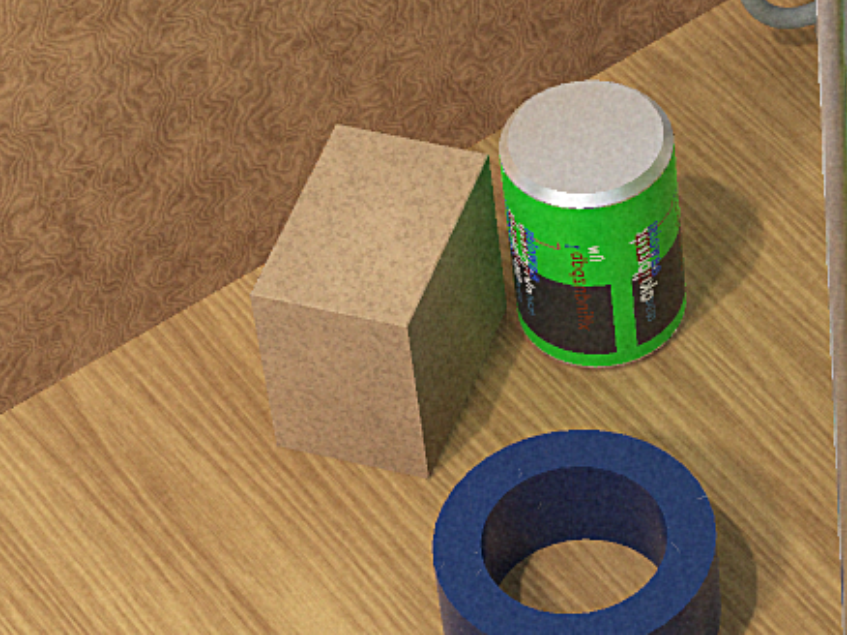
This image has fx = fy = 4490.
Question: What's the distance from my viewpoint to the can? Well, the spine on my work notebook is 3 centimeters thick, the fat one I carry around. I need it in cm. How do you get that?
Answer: Physical size: about 7.3 cm
Edges: (509, 230), (680, 217)
Size in the image = sqrt((680 - 509)^2 + (230 - 217)^2) = 171 px
Depth = focal length * physical size / size in the image = 4490 * 7.3 / 171 = 191.7 cm
